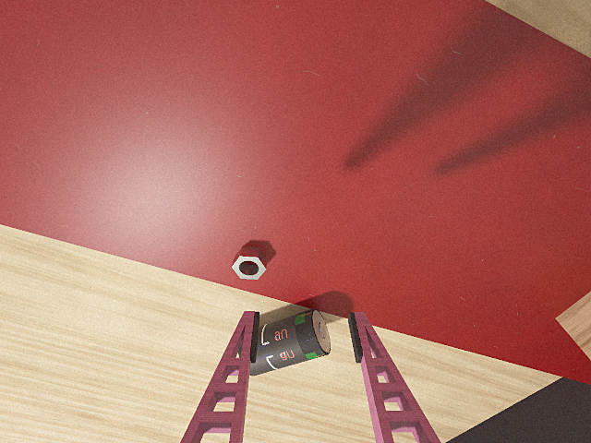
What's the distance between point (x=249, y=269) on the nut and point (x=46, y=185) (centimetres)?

12.7 cm.

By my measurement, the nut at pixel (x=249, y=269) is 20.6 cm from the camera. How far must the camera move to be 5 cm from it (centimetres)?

15.6 cm.

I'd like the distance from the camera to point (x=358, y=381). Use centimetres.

29.1 cm.

